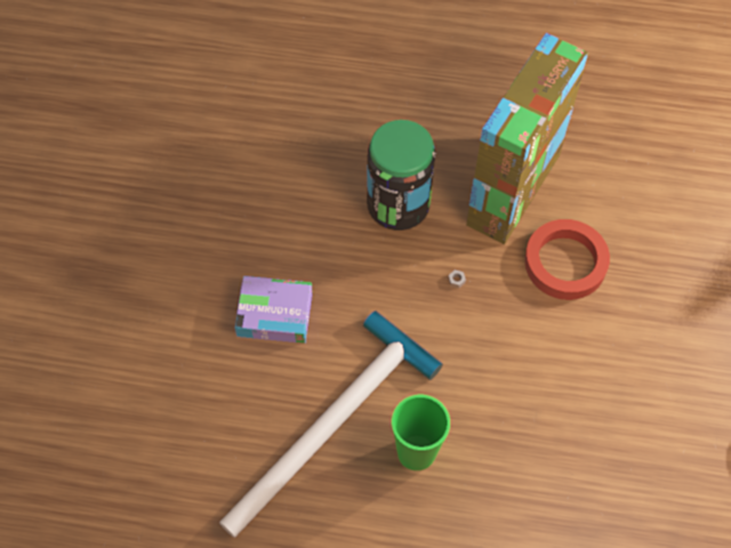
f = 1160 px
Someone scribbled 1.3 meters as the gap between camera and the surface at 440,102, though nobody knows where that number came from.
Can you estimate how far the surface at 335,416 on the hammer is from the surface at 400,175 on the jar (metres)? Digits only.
0.3
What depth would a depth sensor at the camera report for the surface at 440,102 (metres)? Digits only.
1.64
